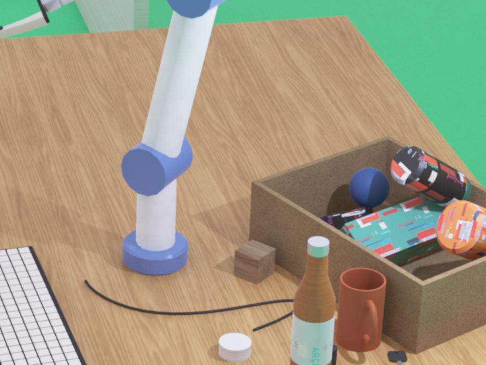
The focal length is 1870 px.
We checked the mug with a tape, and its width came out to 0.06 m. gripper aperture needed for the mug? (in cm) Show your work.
Real size = 6.0 cm (your figure)
Answer: 6.0 cm
